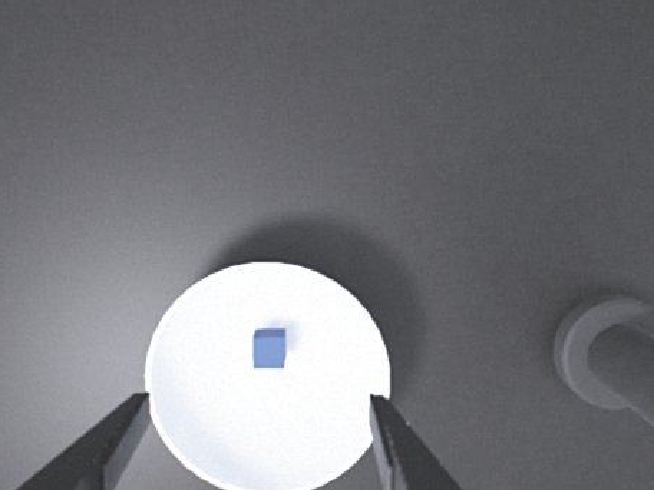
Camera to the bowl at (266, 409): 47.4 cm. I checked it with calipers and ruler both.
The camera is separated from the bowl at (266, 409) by 47.4 cm.
